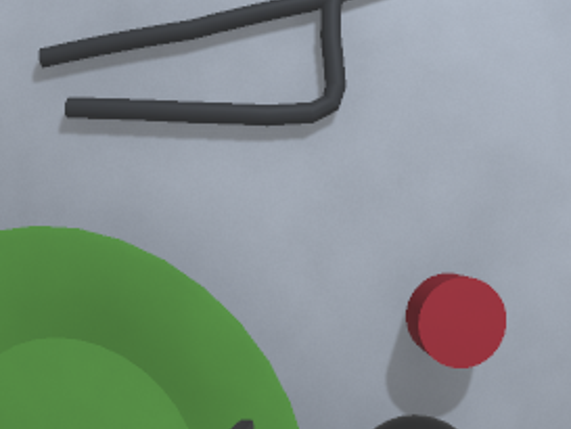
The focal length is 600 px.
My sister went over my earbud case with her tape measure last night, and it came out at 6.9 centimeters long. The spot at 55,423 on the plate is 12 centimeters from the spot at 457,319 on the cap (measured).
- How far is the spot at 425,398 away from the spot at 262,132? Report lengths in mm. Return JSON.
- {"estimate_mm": 91}
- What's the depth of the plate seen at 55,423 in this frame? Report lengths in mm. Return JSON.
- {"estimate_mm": 164}
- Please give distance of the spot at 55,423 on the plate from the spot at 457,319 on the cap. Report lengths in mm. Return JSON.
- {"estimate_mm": 120}
